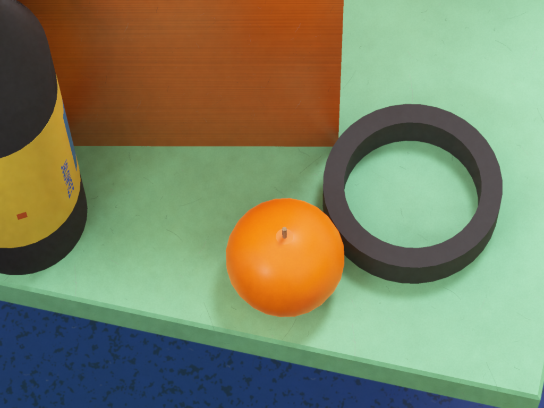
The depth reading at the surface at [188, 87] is 107.5 cm.
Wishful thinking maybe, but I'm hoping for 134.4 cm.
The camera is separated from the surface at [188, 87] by 107.5 cm.
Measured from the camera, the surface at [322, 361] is 110.5 cm away.
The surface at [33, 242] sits 107.6 cm from the camera.
